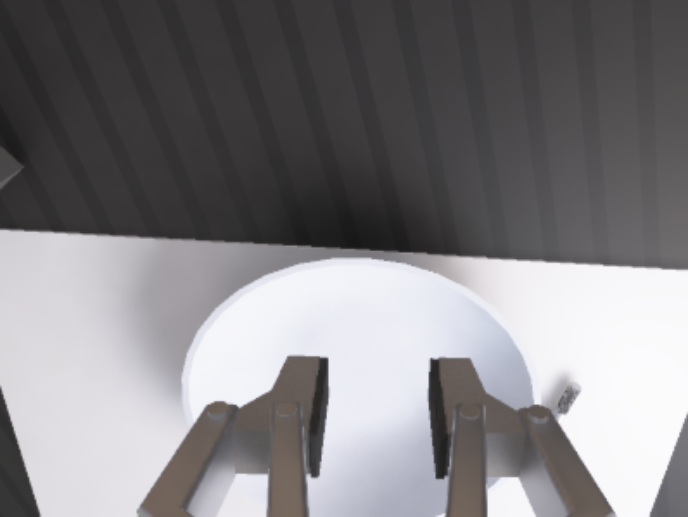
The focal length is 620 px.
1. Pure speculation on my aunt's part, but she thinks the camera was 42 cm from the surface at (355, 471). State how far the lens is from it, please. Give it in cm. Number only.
31
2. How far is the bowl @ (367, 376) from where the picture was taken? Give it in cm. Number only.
29
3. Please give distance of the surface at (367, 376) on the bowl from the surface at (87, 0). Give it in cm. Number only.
19
